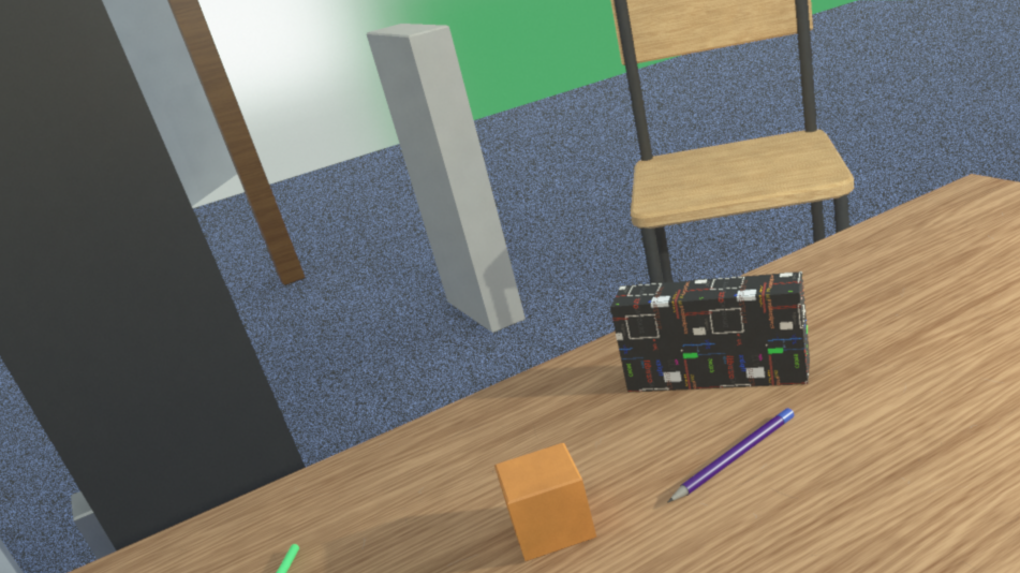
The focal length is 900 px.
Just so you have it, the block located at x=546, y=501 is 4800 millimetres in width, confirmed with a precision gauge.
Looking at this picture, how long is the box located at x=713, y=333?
Approximately 162 millimetres

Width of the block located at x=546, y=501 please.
I think there's been a mix-up: it looks like 54 millimetres, not 4800 millimetres.

